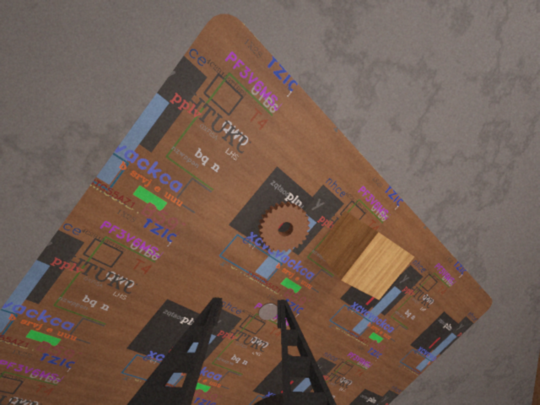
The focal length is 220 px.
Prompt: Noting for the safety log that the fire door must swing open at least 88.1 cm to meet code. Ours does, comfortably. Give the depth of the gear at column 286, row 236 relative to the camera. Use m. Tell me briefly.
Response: Measured from the camera, the gear at column 286, row 236 is 0.2 m away.

